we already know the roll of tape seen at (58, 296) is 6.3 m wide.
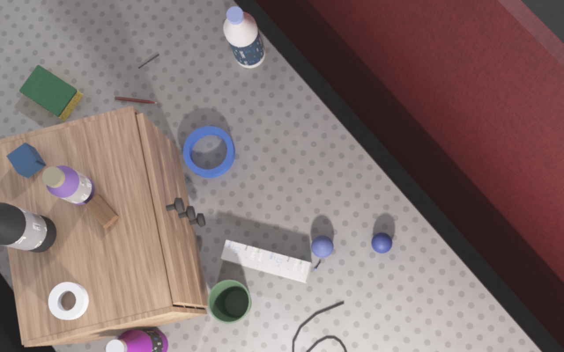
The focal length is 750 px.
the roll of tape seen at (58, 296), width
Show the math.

6.3 m can't be right, so I'll go by the picture.
Depth ≈ 117.4 cm
Edge pixels: (48, 300), (88, 300)
Apparent size = 88 - 48 = 40 px
Physical size = depth · apparent size / focal length = 117.4 · 40 / 750 = 6.3 cm
